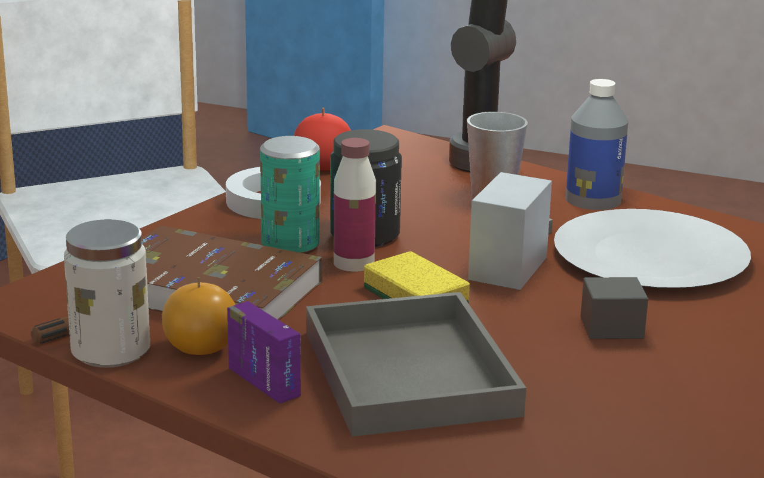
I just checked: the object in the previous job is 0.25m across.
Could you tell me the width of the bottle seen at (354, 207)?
0.04m
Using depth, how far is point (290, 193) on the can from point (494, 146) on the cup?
0.27m
